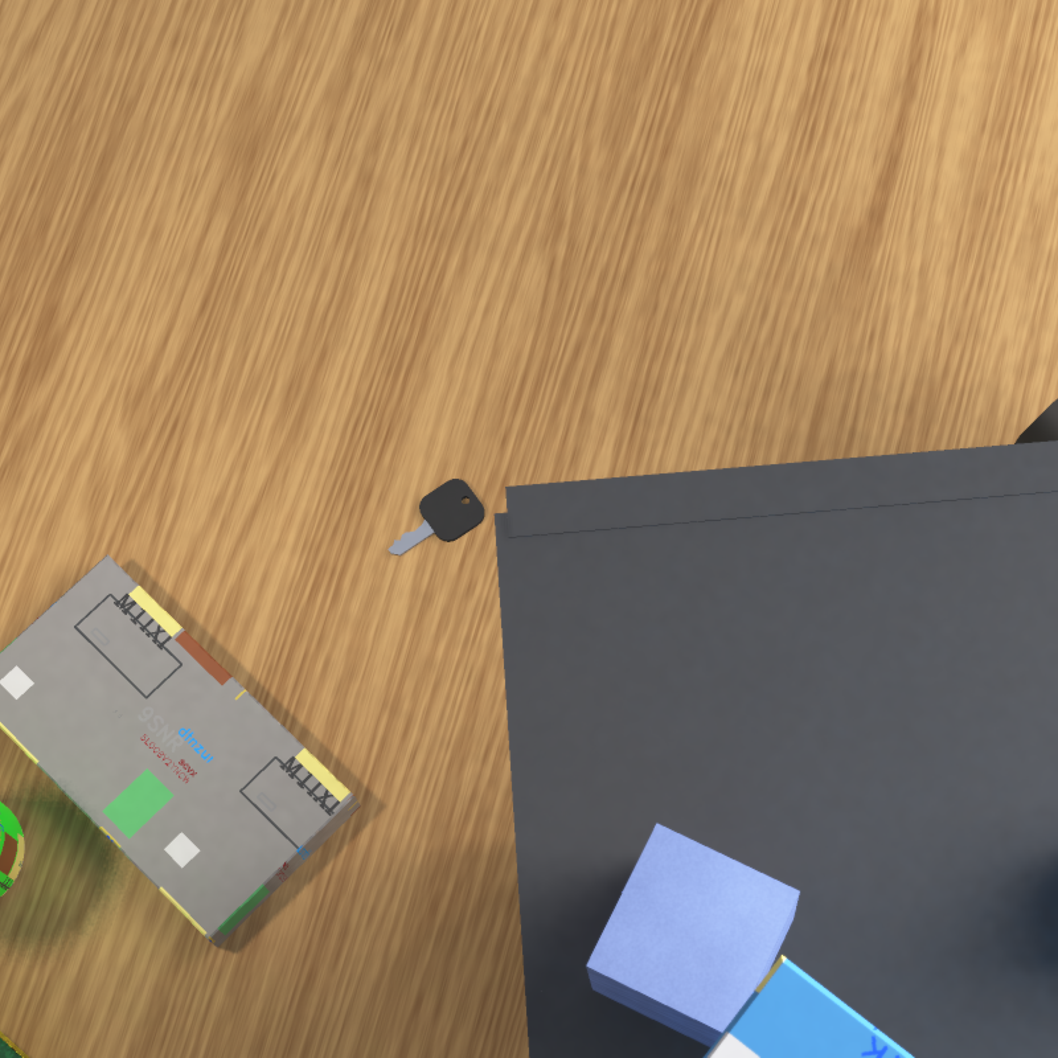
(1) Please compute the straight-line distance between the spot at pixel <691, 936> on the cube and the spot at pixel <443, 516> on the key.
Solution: 21.7 inches
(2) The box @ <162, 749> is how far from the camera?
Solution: 39.8 inches
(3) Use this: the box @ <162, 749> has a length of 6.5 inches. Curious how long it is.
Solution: 6.5 inches
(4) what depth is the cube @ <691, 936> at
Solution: 21.2 inches
